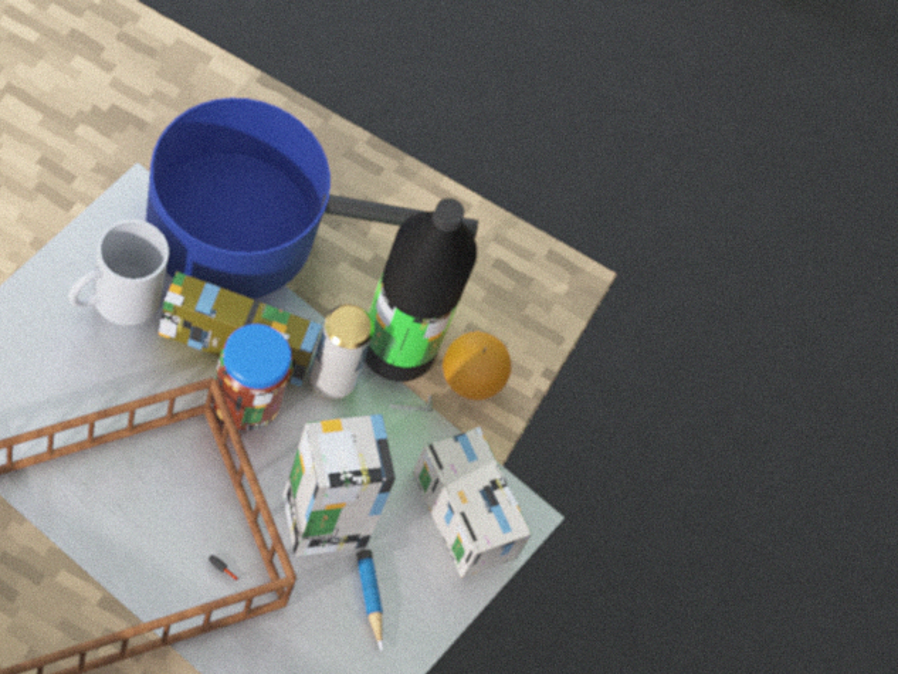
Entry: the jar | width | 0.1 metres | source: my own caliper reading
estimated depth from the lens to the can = 3.23 metres
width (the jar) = 0.1 metres
